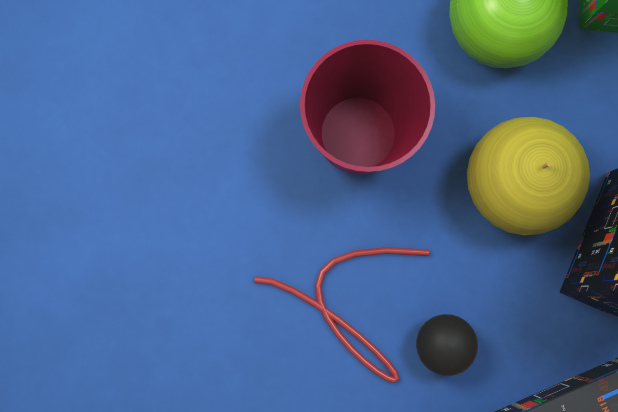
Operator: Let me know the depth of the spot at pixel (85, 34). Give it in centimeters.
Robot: Maybe 59.7 centimetres.
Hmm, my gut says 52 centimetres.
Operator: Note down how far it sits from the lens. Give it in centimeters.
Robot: Approximately 59.7 centimetres.
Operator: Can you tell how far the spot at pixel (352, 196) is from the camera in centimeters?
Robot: The depth is 58.3 centimetres.
